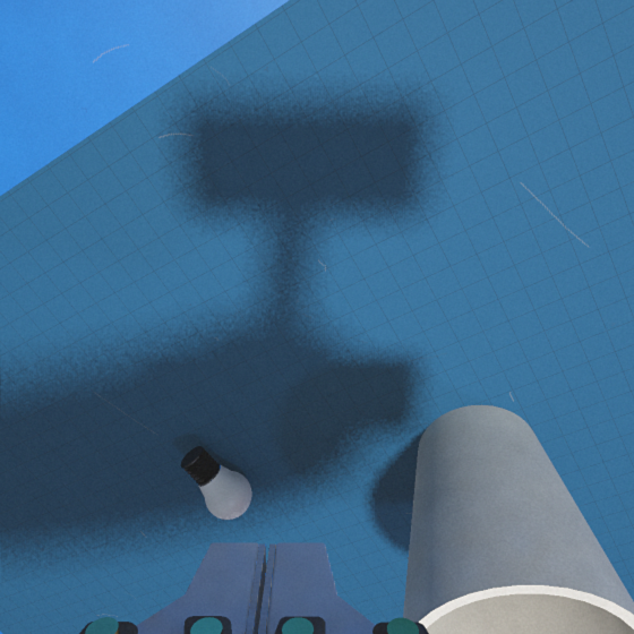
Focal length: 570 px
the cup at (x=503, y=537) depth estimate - 15.6 centimetres.
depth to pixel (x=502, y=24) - 16.4 centimetres.
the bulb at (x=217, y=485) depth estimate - 23.6 centimetres.
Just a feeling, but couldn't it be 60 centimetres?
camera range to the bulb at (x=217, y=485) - 23.6 centimetres.
